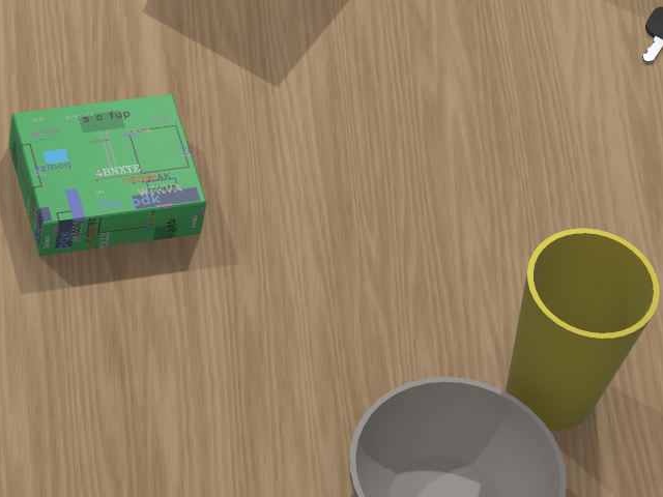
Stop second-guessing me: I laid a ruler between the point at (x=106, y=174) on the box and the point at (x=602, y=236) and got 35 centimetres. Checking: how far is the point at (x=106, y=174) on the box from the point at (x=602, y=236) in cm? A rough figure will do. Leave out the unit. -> 35
